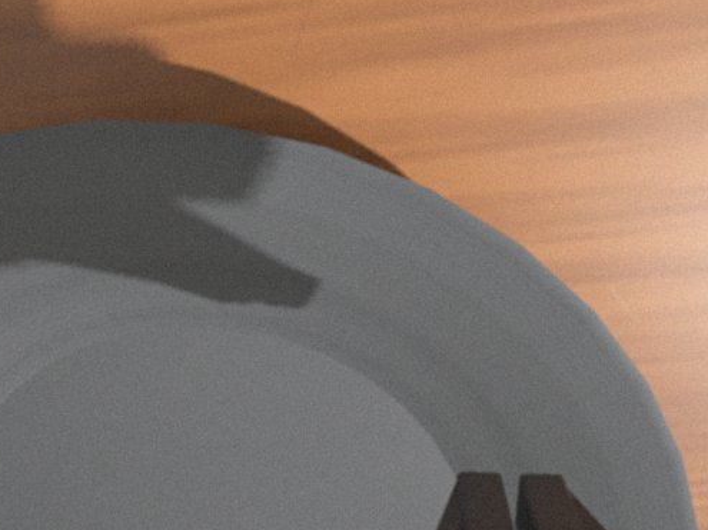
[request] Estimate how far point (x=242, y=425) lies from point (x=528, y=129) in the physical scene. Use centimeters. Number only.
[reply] 8.3
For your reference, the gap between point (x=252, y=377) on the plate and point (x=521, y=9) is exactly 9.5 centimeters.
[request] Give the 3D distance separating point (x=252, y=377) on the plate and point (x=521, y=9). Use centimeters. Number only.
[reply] 9.5
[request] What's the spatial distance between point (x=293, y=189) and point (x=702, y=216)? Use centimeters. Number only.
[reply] 8.6
